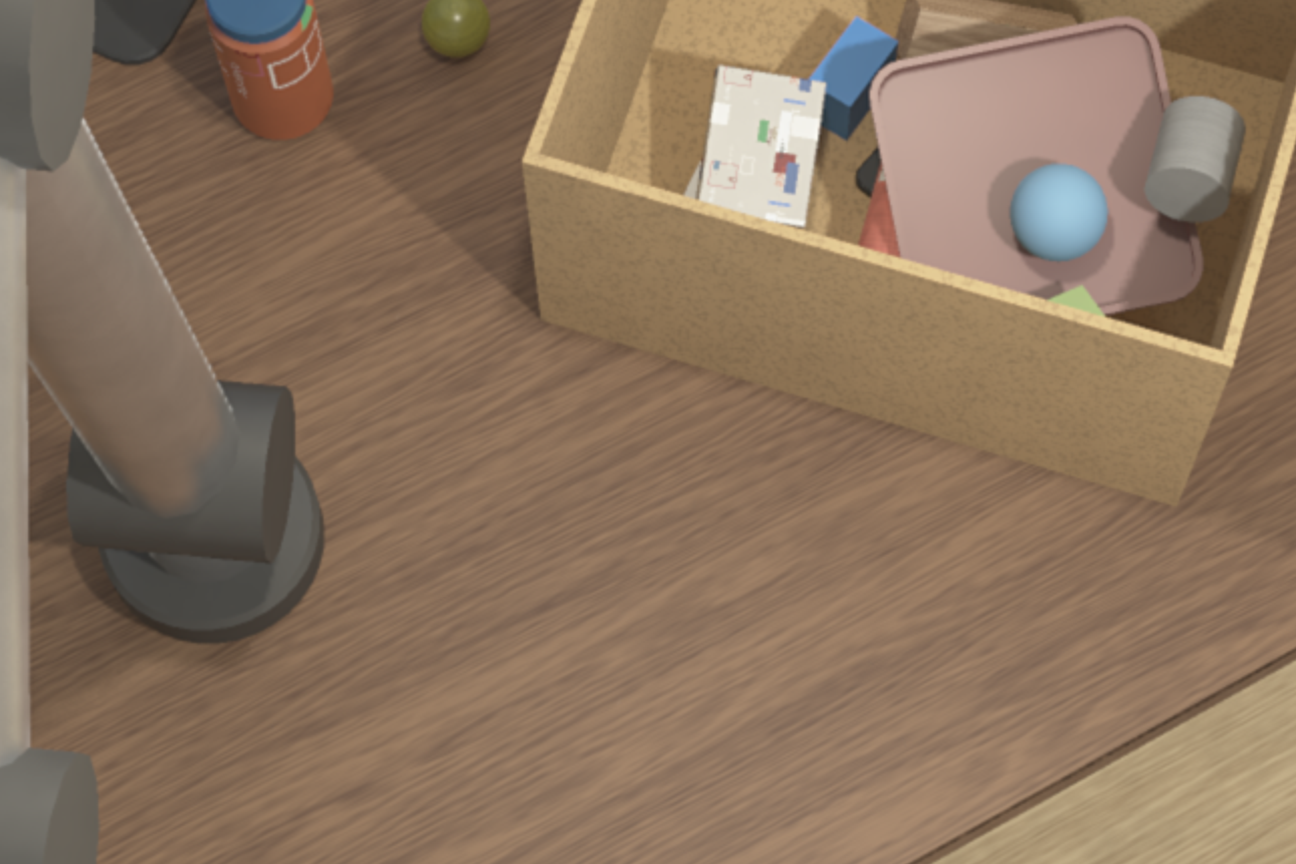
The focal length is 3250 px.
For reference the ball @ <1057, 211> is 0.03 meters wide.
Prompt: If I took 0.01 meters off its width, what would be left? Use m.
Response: 0.02 meters

